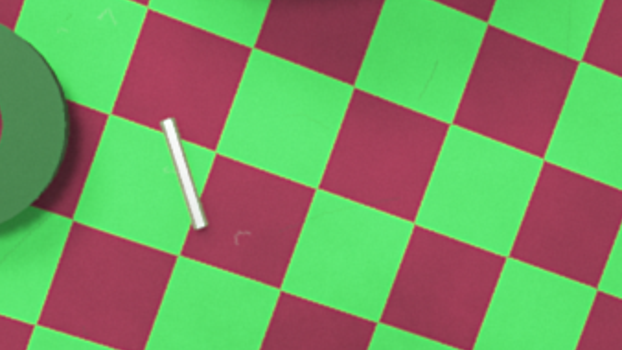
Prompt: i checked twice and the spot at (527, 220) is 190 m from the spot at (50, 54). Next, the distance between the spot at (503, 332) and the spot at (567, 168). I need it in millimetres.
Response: 67 millimeters

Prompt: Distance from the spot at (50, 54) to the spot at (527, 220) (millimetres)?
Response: I think there's been a mix-up: it looks like 186 millimeters, not 190 m.

